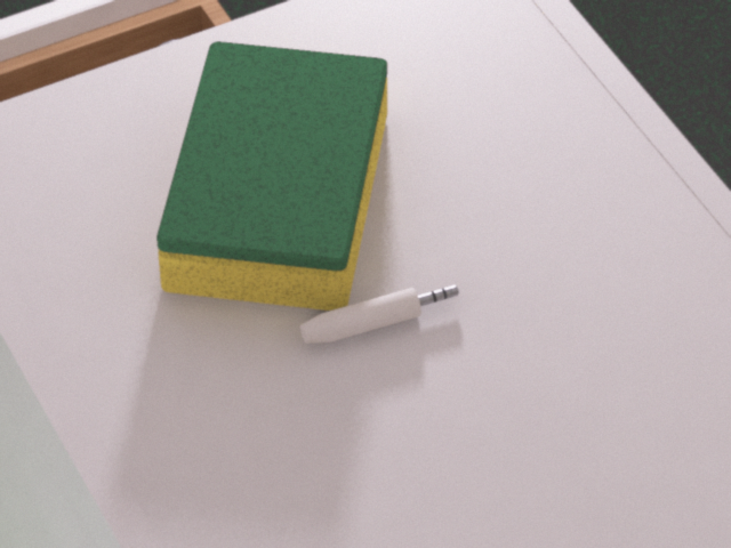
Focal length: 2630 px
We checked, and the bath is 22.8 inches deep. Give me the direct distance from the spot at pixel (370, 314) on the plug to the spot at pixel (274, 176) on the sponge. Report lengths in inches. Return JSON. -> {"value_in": 2.2}
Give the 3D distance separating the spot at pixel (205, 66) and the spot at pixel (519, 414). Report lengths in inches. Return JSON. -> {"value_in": 6.4}
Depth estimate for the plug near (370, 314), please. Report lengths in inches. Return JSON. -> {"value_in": 31.9}
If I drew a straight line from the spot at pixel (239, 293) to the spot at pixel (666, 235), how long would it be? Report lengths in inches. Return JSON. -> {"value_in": 5.5}
